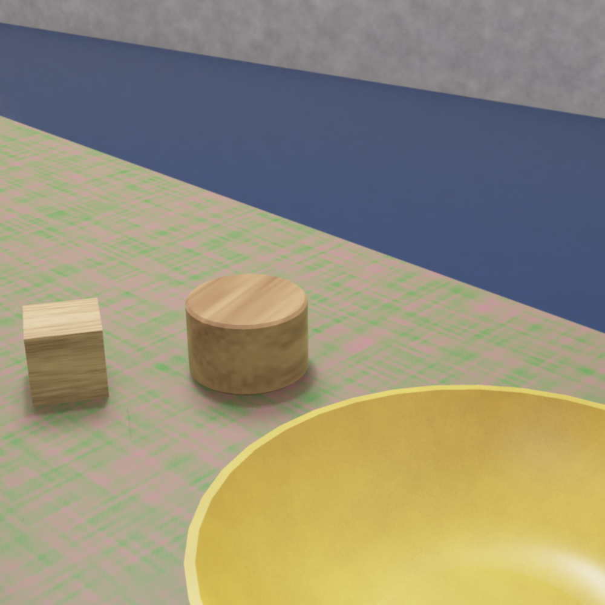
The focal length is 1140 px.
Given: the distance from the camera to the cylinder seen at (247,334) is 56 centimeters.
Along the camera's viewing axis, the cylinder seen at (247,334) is 56 centimeters out.
